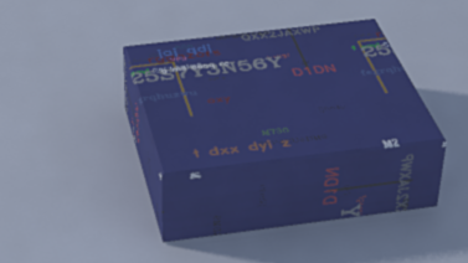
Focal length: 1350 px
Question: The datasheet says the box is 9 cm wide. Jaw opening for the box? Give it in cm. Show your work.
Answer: True size = 9.0 cm, as given
There's nothing to calculate: the width is 9.0 cm.
